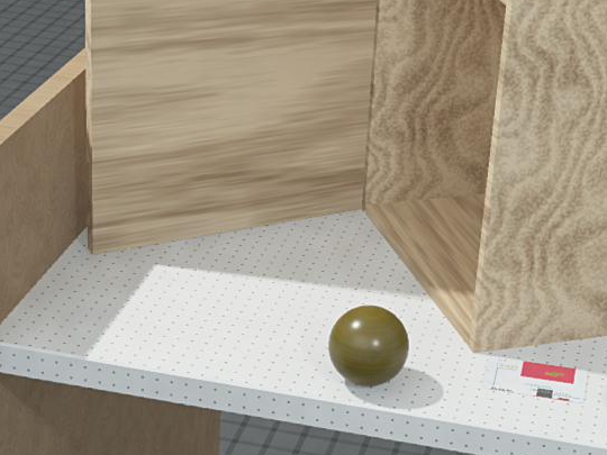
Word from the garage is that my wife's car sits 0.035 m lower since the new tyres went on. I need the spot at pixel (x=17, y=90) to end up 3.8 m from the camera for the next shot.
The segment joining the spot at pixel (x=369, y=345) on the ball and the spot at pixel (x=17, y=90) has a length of 3.2 m.
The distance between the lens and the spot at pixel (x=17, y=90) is 4.4 m.
